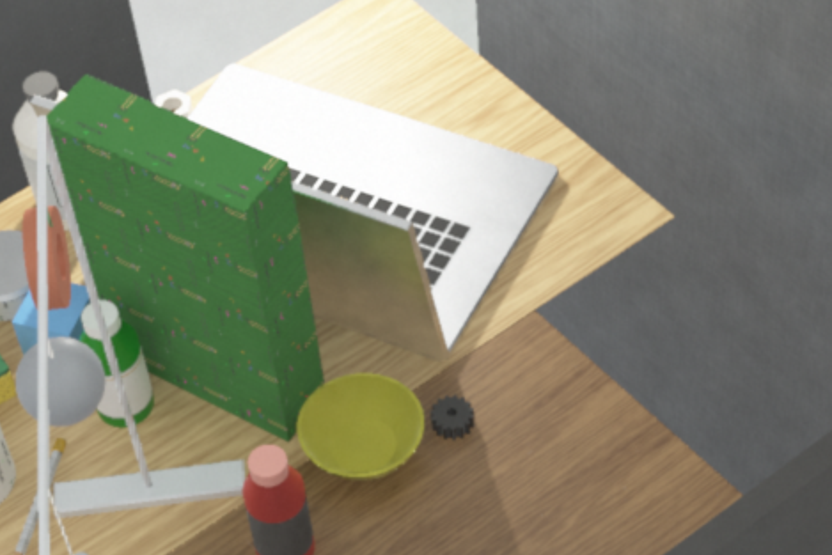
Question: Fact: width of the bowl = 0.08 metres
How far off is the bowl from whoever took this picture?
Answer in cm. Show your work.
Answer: True span: about 8.0 cm (as stated)
Endpoints: (307, 399), (411, 451)
Apparent span = sqrt((411 - 307)^2 + (451 - 399)^2) = 116 px
Focal length: about 2100 px
Distance = focal length * true span / apparent span = 2100 * 8.0 / 116 = 144.8 cm
